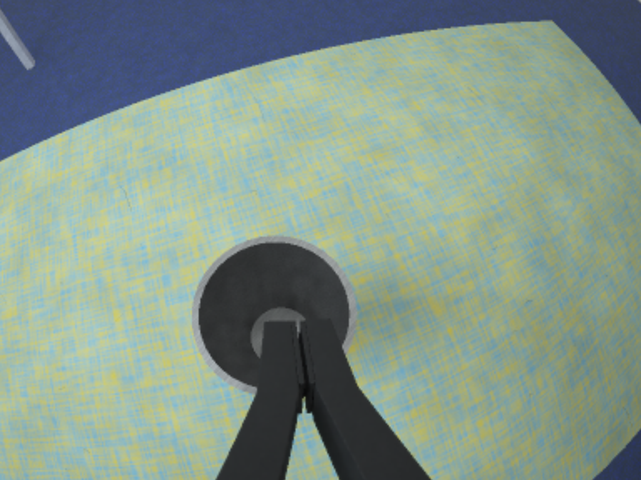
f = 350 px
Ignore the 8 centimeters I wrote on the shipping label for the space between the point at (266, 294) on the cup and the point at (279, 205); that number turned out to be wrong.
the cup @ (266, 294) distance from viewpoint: 21 centimeters.
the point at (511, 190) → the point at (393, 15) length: 143.2 centimeters.
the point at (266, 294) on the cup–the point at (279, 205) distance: 8.8 centimeters.
